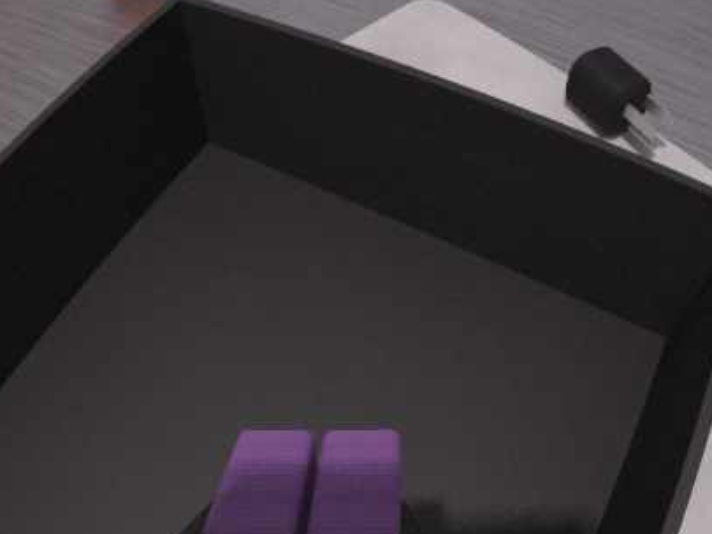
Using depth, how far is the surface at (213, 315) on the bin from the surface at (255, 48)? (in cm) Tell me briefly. About 9.2 centimetres, straight-line.
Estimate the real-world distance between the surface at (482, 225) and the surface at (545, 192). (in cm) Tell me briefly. Somewhere around 3.3 centimetres.
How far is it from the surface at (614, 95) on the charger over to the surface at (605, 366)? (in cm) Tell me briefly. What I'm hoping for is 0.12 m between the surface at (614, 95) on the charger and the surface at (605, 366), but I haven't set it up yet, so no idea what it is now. They're about 11.5 centimetres apart.
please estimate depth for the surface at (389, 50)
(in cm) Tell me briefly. Maybe 33.3 centimetres.
